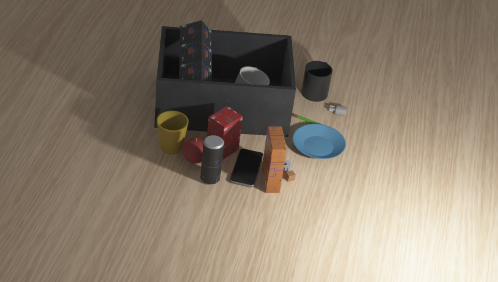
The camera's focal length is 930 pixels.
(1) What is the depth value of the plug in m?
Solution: 2.72m
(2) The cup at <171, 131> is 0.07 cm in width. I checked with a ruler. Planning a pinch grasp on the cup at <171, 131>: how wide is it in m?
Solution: 0.07 cm can't be right. It looks like about 0.07m.
